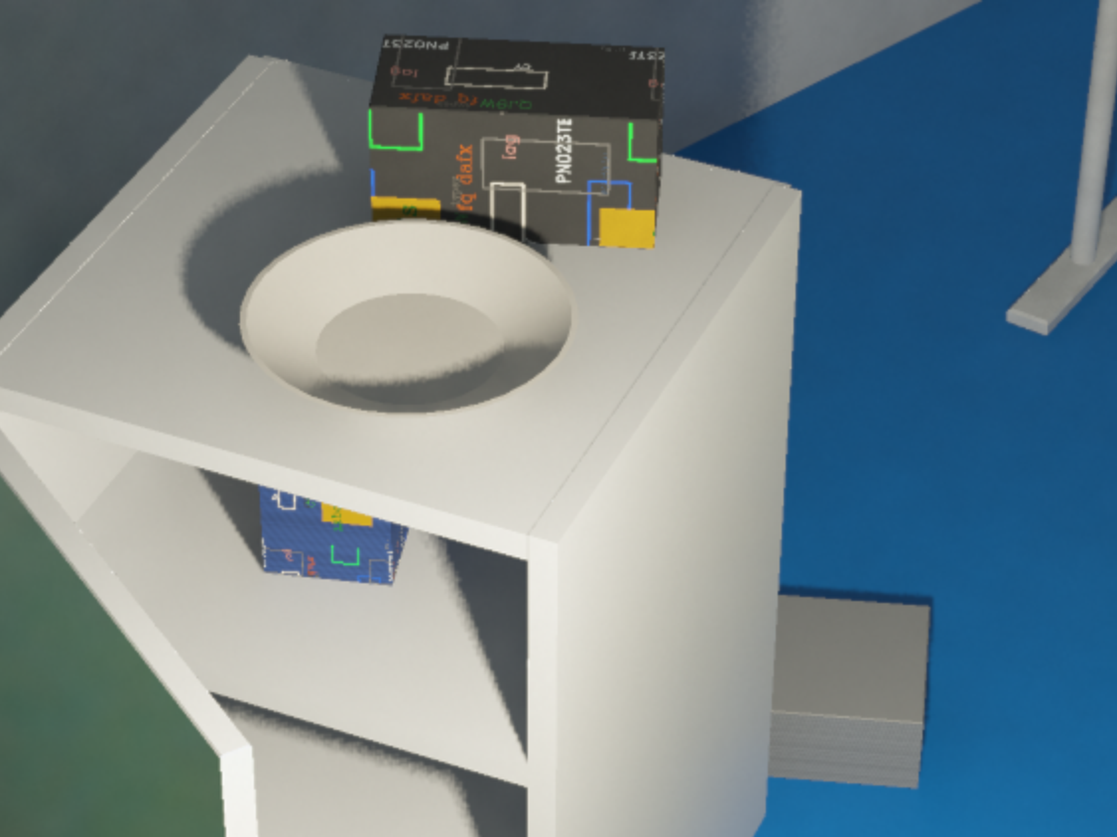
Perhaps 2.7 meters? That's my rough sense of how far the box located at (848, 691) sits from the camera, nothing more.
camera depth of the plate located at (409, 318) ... 1.72 meters
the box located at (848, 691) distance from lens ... 2.1 meters
